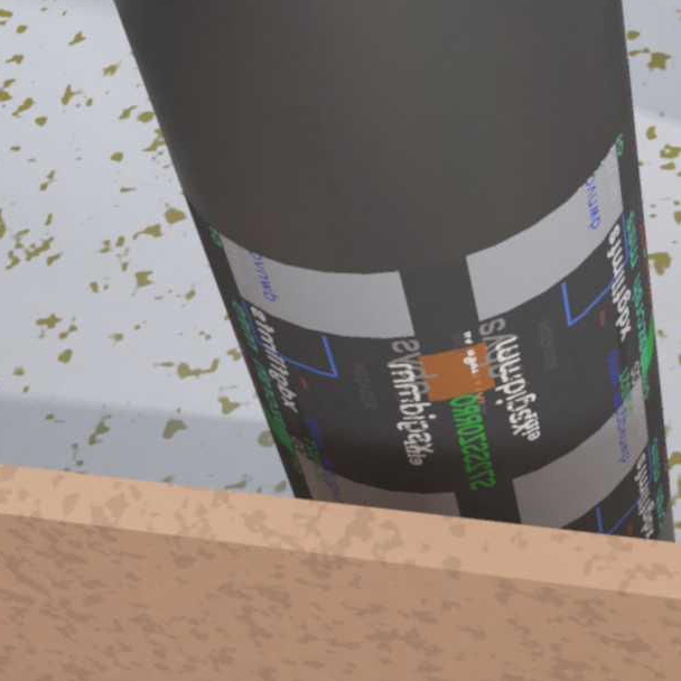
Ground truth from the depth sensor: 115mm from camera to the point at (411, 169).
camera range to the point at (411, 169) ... 115mm
